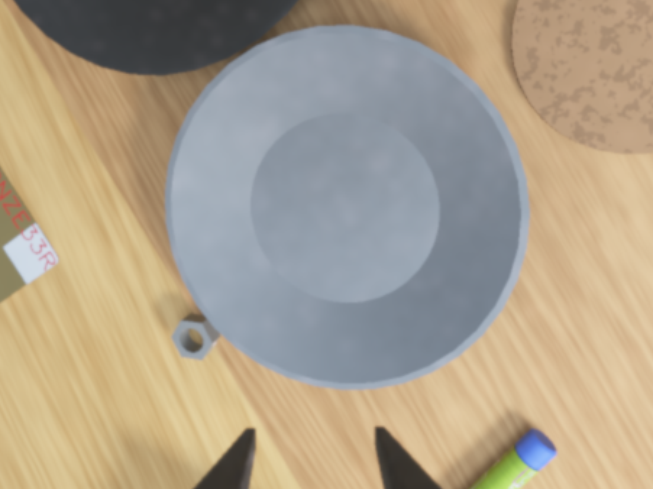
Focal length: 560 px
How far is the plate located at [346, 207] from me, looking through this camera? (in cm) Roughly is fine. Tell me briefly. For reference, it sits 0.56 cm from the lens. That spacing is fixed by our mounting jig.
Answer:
0.56 cm can't be right. It looks like about 25 cm.
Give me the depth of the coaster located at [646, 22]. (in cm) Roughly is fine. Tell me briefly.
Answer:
Roughly 20 cm.
